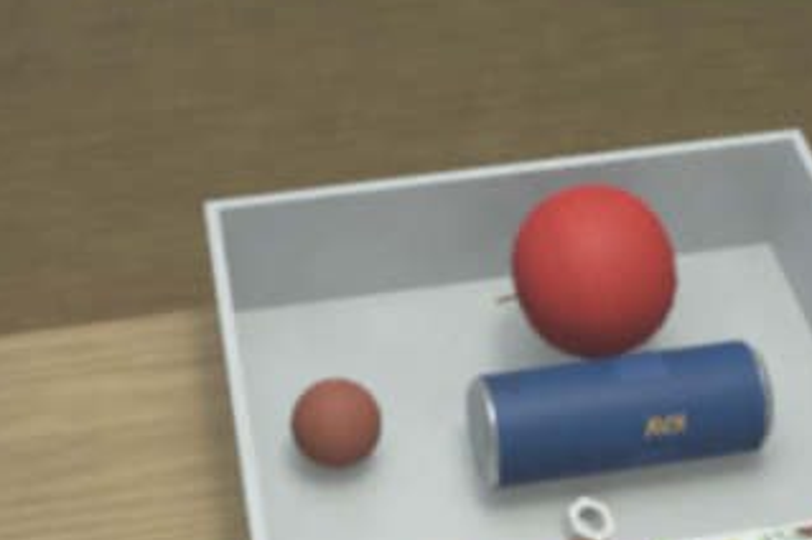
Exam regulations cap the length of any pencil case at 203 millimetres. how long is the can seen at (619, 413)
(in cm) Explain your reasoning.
Depth ≈ 72.5 cm
Edges: (469, 435), (768, 392)
Apparent size = √((768 - 469)² + (435 - 392)²) = 302 px
Focal length ≈ 1610 px
Real size = depth · apparent size / focal length = 72.5 · 302 / 1610 = 13.6 cm
